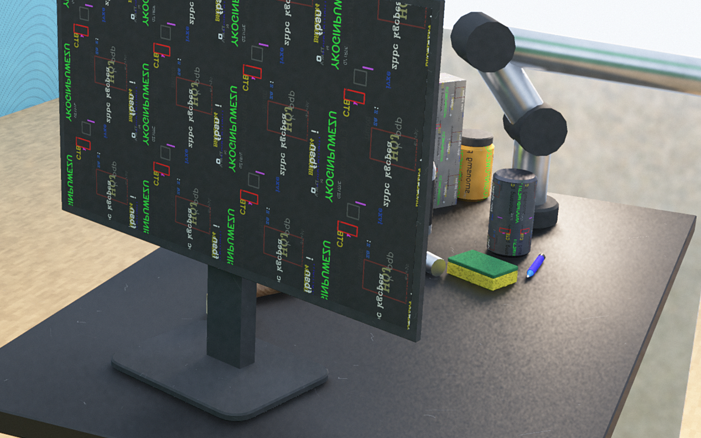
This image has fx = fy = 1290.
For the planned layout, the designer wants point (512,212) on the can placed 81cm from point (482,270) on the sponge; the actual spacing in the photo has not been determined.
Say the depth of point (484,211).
Point (484,211) sits about 213cm away.
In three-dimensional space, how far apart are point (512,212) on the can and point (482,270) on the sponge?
Close to 14cm.
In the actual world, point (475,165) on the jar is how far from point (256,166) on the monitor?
Straight line: 81cm.
